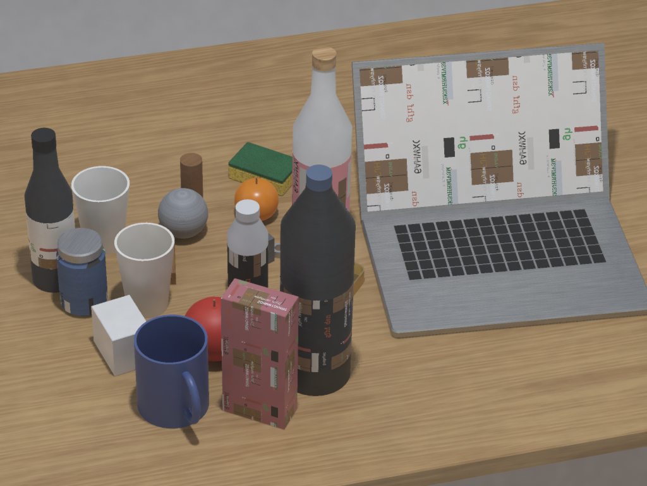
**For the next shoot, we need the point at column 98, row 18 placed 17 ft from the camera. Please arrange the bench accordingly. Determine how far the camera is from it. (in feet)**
around 14.5 ft

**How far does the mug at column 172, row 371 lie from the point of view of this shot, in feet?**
around 7.9 ft

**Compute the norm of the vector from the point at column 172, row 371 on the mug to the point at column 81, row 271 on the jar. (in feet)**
around 0.8 ft

